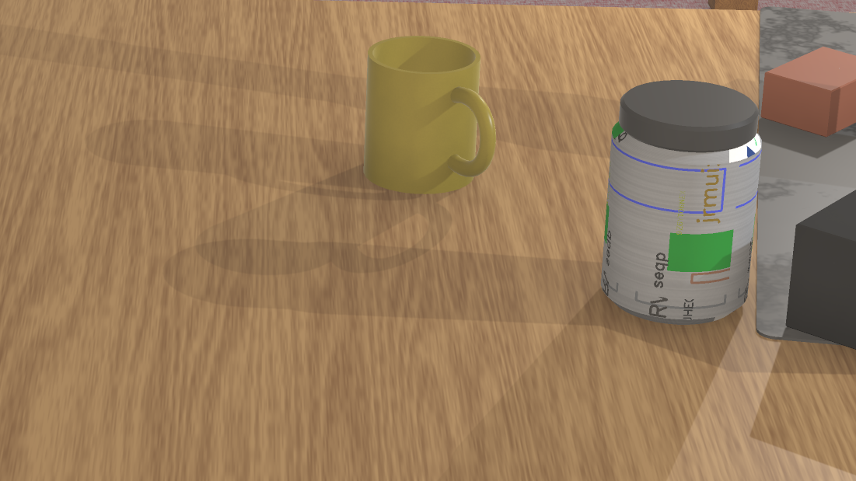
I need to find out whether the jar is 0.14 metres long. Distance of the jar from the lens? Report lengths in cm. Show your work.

True size ~ 13.6 cm
Edges: (671, 323), (691, 80)
Size in pixels = sqrt((691 - 671)**2 + (323 - 80)**2) = 244 px
Focal length ~ 2660 px
Distance from the camera = focal length * true size / size in pixels = 2660 * 13.6 / 244 = 148.3 cm
